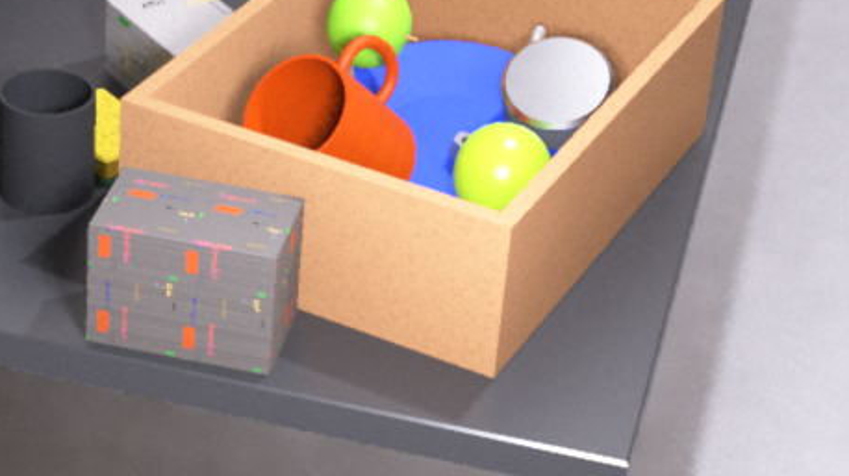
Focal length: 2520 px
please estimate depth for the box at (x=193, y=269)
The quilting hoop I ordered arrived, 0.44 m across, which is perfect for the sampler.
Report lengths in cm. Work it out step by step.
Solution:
True size ≈ 14.5 cm
Endpoints: (88, 251), (298, 289)
Apparent size = sqrt((298 - 88)^2 + (289 - 251)^2) = 213 px
Depth = focal length * true size / apparent size = 2520 * 14.5 / 213 = 171.5 cm
